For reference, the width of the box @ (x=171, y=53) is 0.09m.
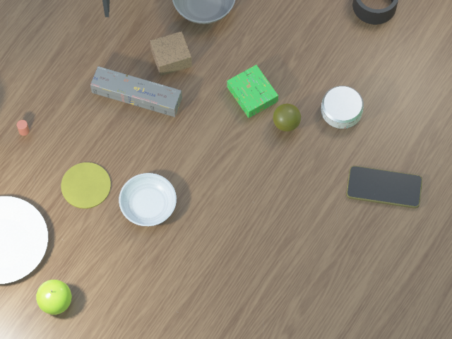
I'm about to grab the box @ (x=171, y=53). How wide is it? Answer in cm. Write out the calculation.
Actual size = 9.0 cm, as given
Answer: 9.0 cm
